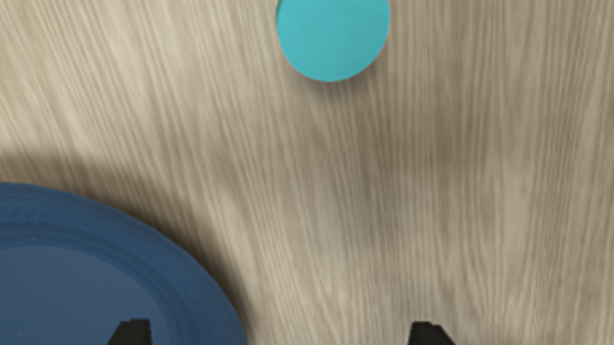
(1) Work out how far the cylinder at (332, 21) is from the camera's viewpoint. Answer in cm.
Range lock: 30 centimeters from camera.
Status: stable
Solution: 30 centimeters
